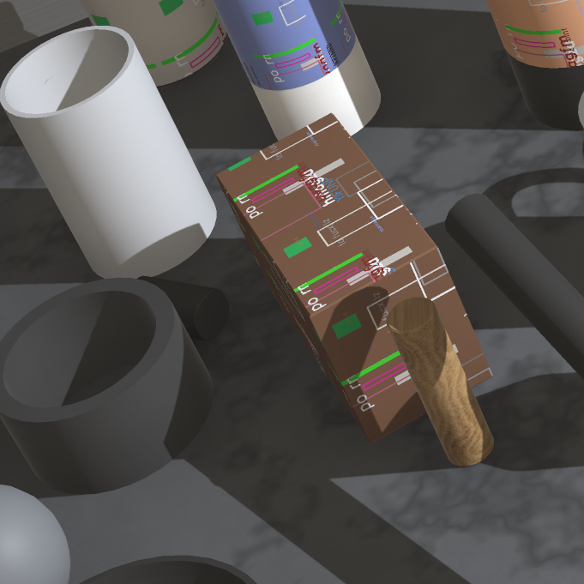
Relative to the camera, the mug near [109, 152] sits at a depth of 118cm.
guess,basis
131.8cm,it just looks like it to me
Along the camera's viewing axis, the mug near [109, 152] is 118cm out.
